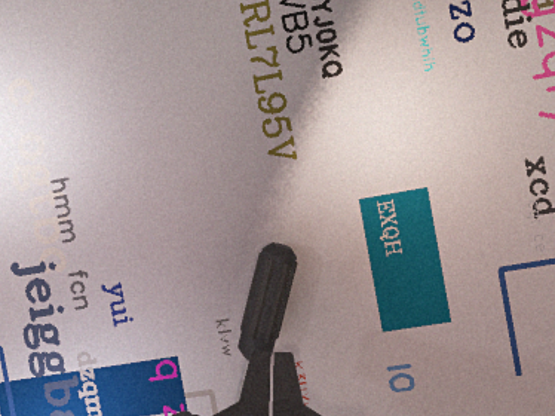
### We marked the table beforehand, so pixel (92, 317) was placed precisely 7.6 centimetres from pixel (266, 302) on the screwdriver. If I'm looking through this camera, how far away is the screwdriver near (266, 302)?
15.2 centimetres

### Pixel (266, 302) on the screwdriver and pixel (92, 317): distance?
7.6 centimetres

